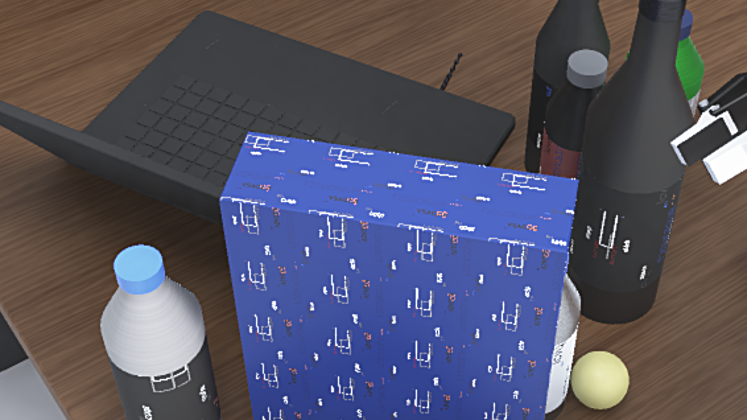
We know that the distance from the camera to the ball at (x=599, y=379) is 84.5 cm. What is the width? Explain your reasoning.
Depth = 84.5 cm (your figure)
Edges: (573, 388), (626, 371)
Size in pixels = sqrt((626 - 573)^2 + (388 - 371)^2) = 56 px
Focal length: about 1270 px
Real size = depth * size in pixels / focal length = 84.5 * 56 / 1270 = 3.7 cm
